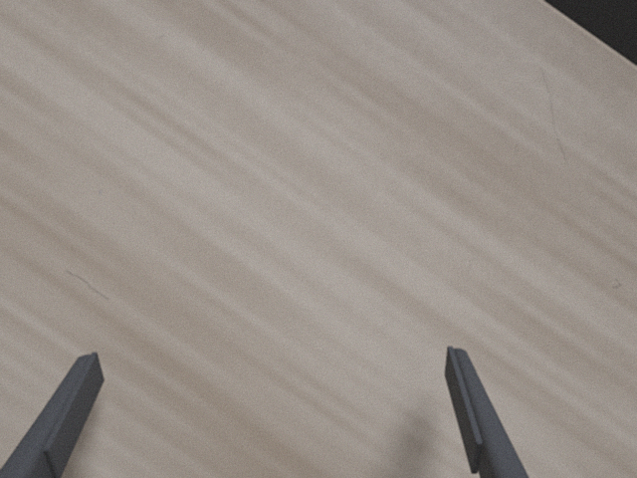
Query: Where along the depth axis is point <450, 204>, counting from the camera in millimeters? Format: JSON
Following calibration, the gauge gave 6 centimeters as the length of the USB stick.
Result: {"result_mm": 125}
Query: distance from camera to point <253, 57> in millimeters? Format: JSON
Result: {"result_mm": 124}
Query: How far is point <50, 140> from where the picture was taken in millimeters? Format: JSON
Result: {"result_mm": 121}
